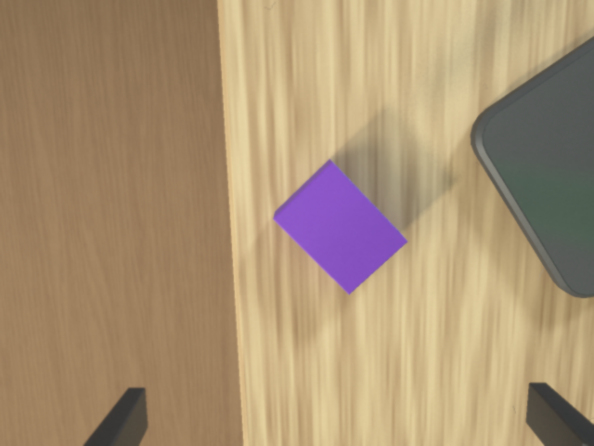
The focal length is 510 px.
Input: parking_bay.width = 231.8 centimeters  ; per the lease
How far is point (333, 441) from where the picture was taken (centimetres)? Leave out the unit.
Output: 19.1
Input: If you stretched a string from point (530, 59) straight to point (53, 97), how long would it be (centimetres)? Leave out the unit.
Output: 101.9
